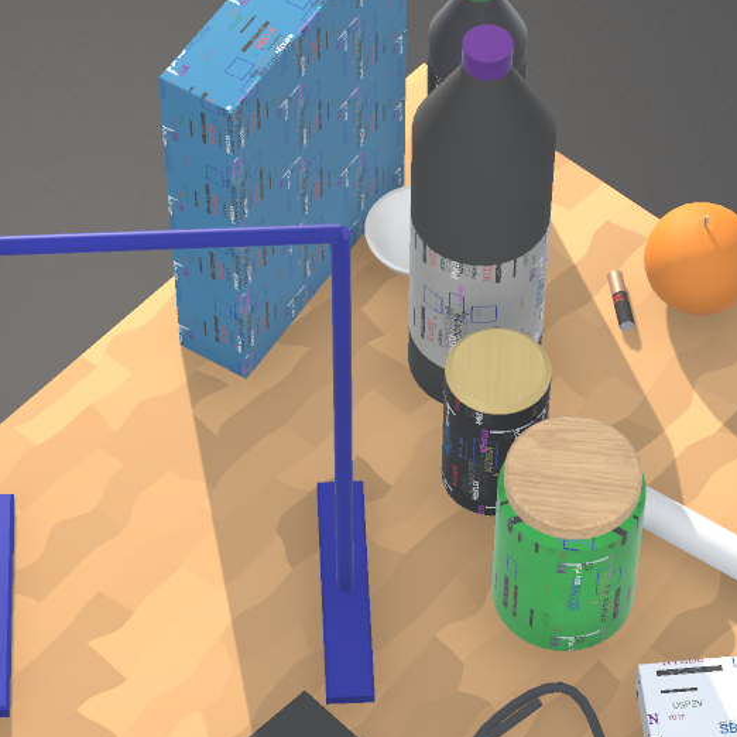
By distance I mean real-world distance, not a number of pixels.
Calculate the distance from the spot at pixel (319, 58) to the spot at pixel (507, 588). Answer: roughly 0.35 metres
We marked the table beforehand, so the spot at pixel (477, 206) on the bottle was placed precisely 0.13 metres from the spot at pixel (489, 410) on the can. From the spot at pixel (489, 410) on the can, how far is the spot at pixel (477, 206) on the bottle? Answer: 0.13 metres
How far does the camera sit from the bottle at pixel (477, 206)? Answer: roughly 1.99 metres
